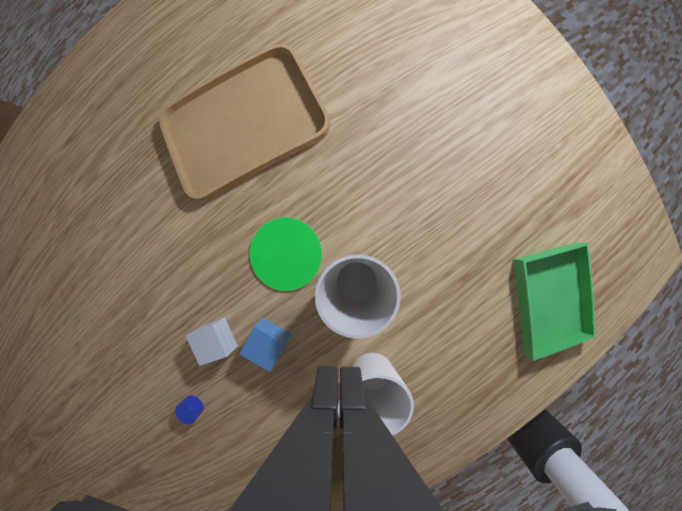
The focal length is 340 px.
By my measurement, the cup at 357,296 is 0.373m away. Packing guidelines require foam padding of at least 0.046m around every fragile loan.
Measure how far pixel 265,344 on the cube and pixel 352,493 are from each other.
~0.296m.

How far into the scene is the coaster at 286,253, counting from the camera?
~0.373m.

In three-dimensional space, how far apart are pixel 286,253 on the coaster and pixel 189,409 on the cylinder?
~0.229m.

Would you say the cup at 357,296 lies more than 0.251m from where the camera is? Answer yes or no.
Yes.

